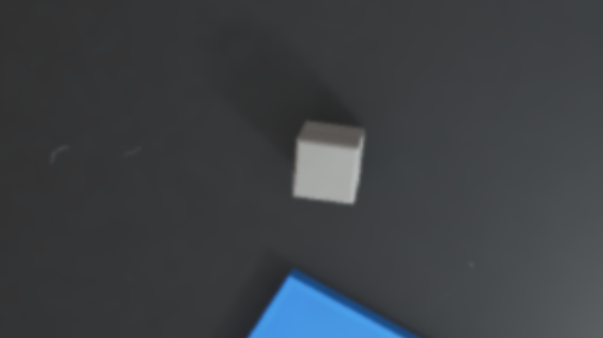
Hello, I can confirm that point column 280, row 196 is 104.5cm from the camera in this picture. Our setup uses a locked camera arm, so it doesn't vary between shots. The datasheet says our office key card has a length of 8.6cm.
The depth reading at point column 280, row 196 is 104.5cm.
